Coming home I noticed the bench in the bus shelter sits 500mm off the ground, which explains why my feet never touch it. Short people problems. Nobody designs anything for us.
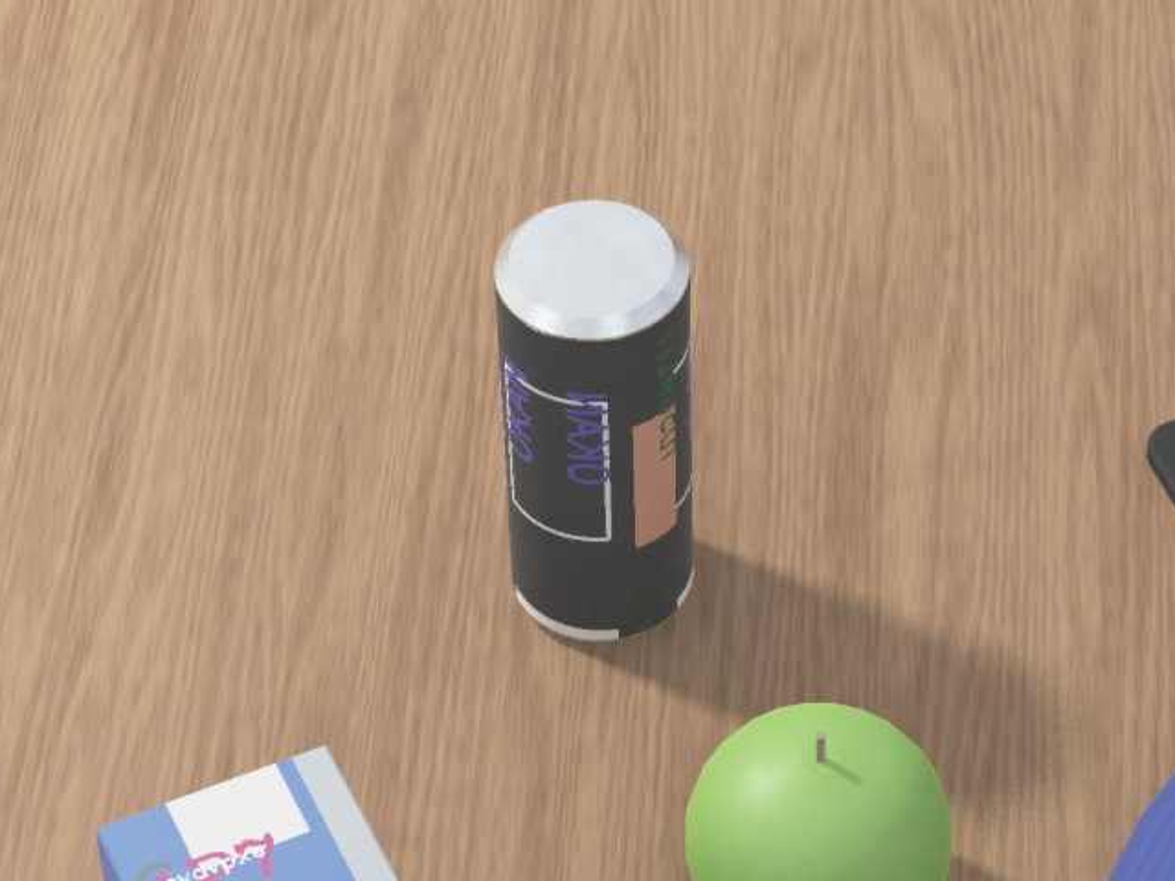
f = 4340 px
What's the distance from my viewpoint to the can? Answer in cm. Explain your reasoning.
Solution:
True size ~ 5.2 cm
Endpoints: (503, 422), (691, 419)
Size in pixels = sqrt((691 - 503)**2 + (422 - 419)**2) = 188 px
Distance from the camera = focal length * true size / size in pixels = 4340 * 5.2 / 188 = 120.0 cm
